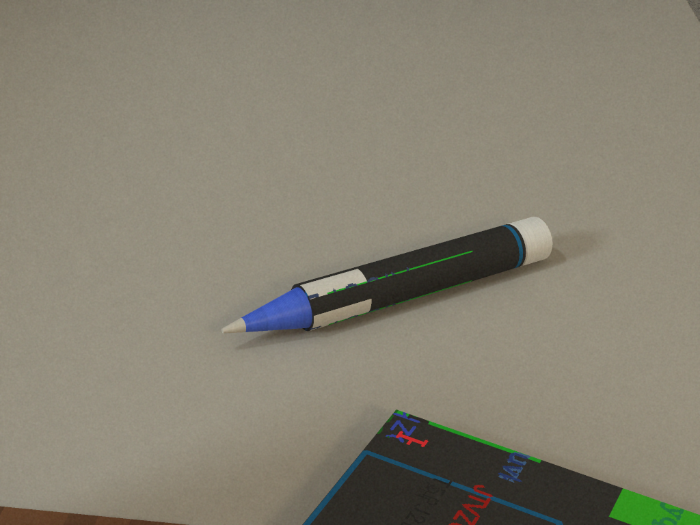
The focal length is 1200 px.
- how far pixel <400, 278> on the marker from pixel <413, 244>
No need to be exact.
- around 0.05 m
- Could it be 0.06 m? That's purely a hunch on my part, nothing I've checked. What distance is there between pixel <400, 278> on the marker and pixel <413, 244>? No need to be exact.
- around 0.05 m
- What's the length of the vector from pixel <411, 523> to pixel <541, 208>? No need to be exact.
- around 0.23 m
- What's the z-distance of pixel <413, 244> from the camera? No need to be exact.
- around 0.5 m
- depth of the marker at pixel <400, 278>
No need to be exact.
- around 0.45 m
